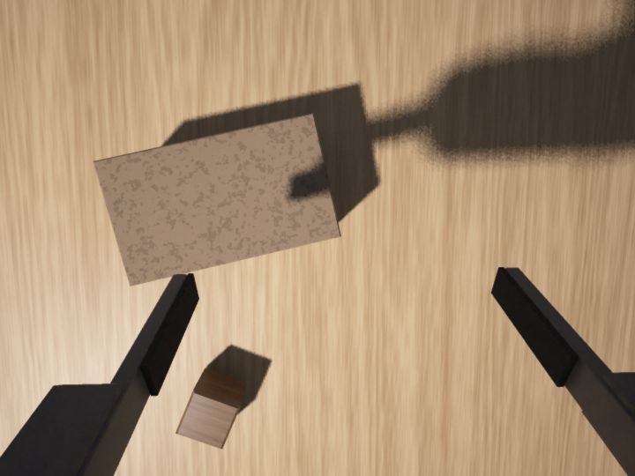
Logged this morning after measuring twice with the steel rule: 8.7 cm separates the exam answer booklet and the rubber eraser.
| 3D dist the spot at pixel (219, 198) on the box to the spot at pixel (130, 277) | 5.9 cm |
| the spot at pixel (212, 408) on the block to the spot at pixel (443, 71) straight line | 25.1 cm |
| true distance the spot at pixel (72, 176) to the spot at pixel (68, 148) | 1.7 cm |
